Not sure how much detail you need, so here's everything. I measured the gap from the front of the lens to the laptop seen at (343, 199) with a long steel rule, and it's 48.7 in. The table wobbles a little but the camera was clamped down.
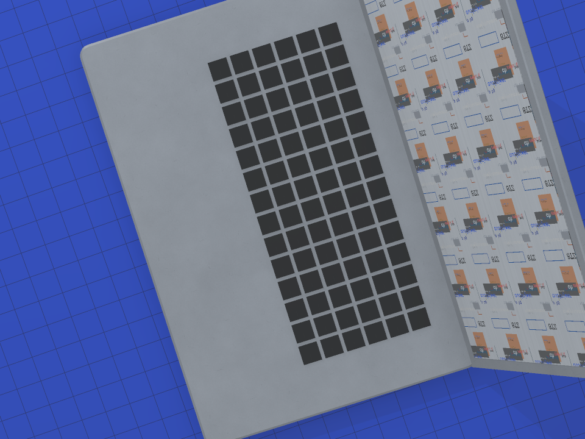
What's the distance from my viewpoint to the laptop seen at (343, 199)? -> 48.7 in
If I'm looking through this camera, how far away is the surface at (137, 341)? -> 49.6 in
